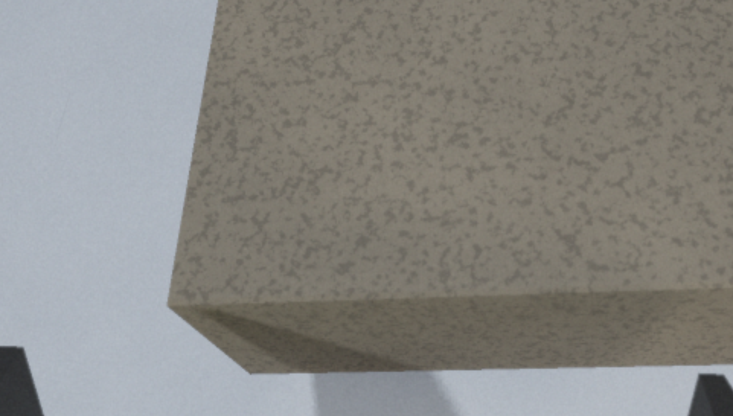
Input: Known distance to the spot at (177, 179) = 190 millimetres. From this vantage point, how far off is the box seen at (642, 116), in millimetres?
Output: Approx. 130 millimetres.
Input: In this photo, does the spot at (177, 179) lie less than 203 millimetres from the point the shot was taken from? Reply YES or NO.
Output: YES.
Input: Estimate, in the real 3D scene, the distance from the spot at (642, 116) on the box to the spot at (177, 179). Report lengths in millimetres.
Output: Approx. 100 millimetres.
